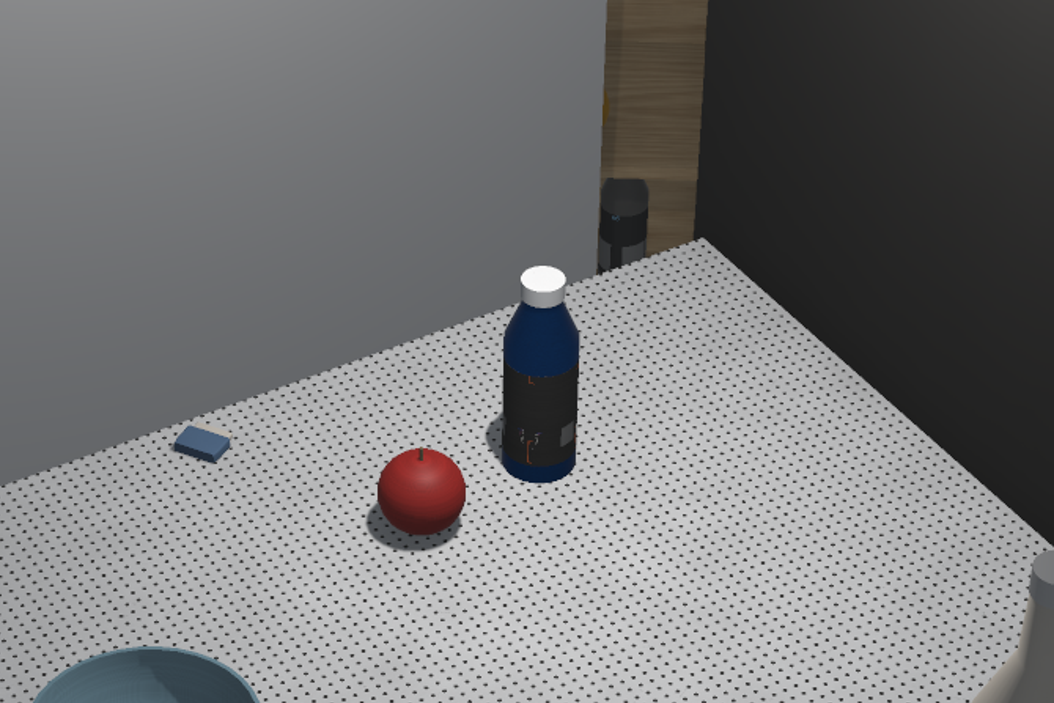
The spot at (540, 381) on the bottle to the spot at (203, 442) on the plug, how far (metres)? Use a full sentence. The vector from the spot at (540, 381) on the bottle to the spot at (203, 442) on the plug has a length of 0.25 m.
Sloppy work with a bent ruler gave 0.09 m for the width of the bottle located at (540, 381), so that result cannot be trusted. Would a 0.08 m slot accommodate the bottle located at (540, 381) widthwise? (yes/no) Yes
